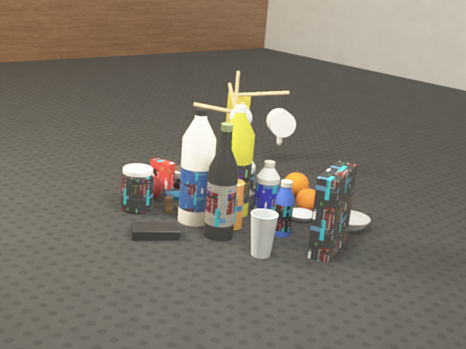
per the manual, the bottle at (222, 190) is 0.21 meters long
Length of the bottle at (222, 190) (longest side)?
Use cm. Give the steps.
Physical span ≈ 21.0 cm (as stated)
So the length is 21.0 cm.
